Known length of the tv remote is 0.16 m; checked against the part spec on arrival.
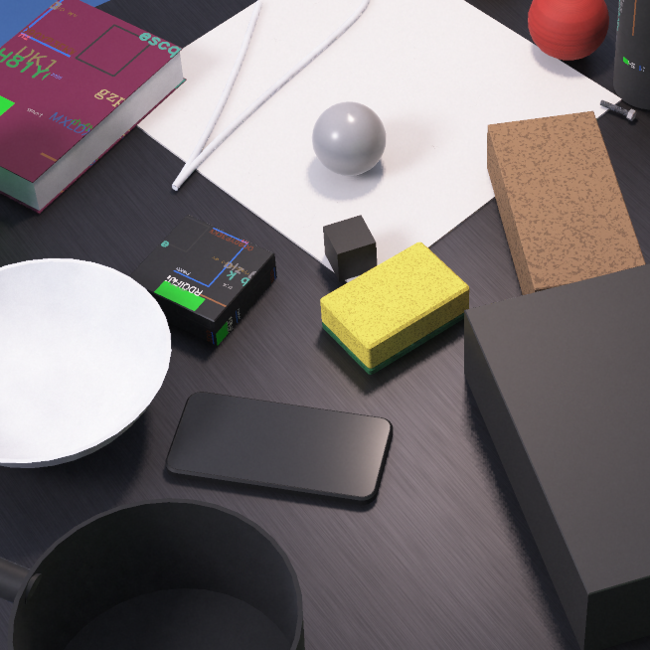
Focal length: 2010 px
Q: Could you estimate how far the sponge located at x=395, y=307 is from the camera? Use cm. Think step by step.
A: Physical size ≈ 9.7 cm
Edges: (337, 342), (452, 271)
Apparent size = √((452 − 337)² + (342 − 271)²) = 135 px
Distance from the camera = focal length × physical size / apparent size = 2010 × 9.7 / 135 = 144.4 cm
